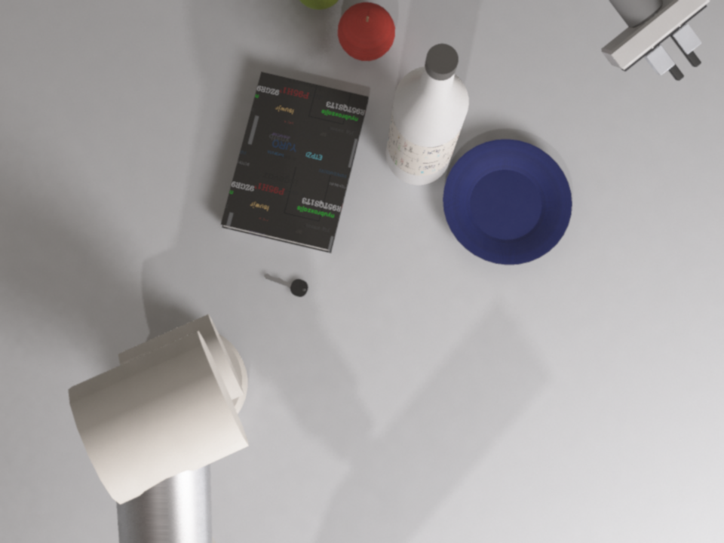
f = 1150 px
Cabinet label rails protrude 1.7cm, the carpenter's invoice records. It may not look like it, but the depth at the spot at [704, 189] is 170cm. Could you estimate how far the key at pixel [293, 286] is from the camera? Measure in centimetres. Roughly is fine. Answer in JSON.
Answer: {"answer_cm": 165}
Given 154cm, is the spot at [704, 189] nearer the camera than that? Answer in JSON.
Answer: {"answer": false}
